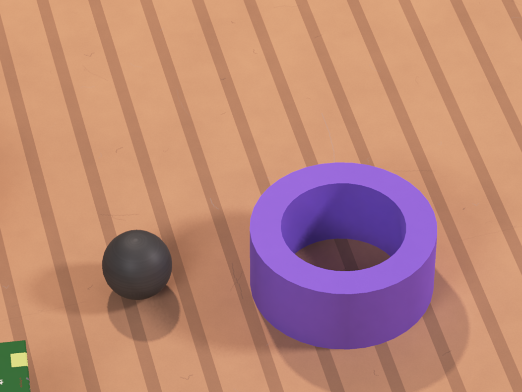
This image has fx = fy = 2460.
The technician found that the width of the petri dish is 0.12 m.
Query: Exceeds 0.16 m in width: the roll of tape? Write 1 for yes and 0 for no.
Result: 0
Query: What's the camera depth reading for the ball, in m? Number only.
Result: 1.48
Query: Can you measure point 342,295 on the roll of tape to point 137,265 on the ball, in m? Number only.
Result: 0.13
